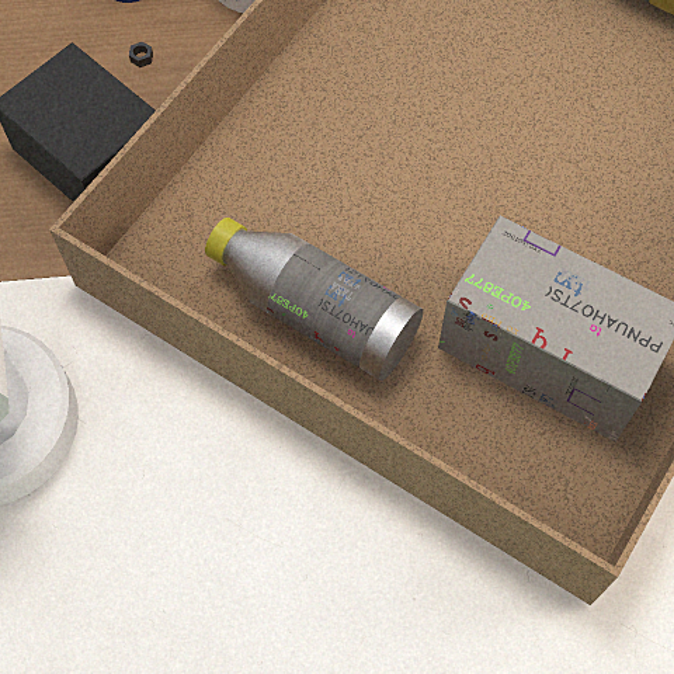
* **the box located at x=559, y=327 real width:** 0.13 metres
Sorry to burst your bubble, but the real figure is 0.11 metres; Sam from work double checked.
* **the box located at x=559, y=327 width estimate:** 0.11 metres
